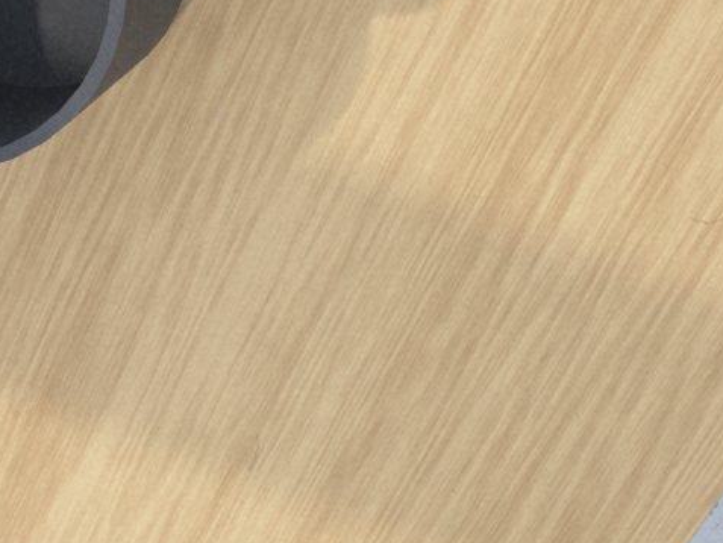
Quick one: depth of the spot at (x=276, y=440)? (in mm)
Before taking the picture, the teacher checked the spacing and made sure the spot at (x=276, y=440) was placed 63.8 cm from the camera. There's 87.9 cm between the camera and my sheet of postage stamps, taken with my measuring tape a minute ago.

638 mm

